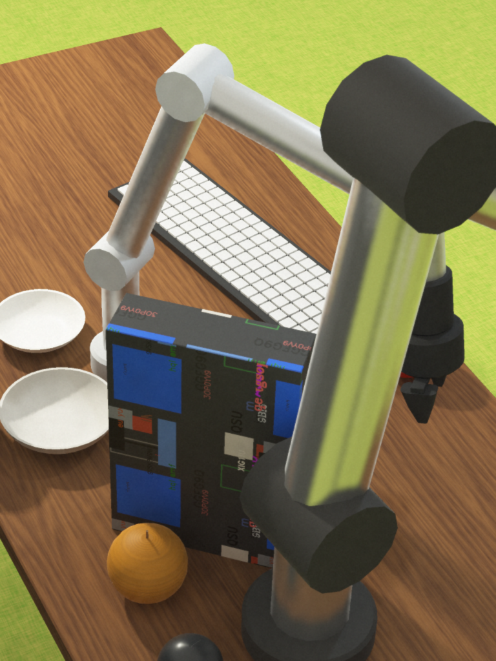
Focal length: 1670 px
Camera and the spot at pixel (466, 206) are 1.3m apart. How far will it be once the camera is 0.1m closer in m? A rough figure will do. That would be 1.2m.
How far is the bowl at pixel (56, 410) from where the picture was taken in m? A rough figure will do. That's 1.9m.
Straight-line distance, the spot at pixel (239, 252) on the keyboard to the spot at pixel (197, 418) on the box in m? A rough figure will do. It comes to 0.5m.
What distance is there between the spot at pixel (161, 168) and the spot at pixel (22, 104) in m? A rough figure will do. Straight line: 0.7m.
